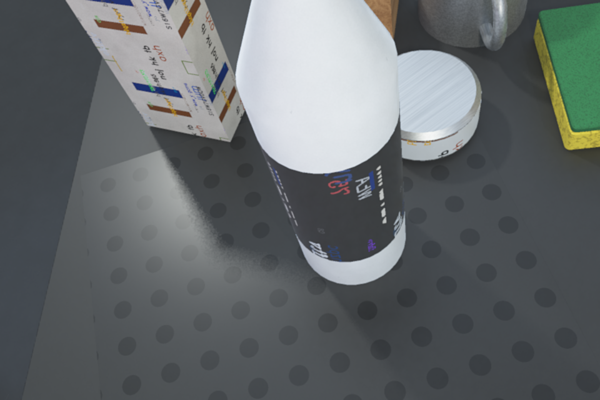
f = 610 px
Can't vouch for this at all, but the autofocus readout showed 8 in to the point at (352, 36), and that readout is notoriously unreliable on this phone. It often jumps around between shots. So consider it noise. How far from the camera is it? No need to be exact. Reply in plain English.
10 in, roughly.
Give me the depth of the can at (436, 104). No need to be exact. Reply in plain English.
The depth is 18 in.
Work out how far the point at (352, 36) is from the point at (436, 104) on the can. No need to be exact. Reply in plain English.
I'd say 8 in.
